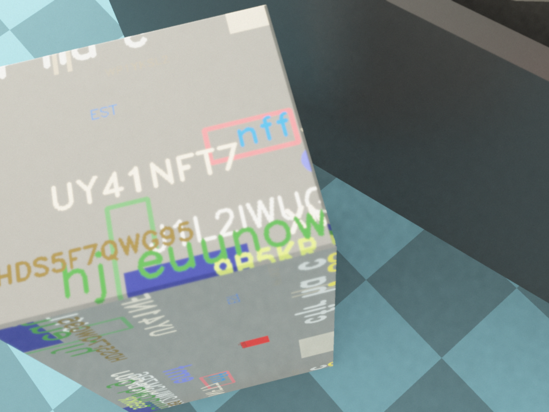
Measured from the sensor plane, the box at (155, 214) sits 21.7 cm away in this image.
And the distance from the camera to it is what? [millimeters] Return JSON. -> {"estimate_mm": 217}
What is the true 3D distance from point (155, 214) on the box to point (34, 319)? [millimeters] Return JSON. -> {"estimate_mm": 46}
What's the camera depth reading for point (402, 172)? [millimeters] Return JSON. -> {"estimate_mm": 357}
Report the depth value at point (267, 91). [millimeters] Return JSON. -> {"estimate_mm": 232}
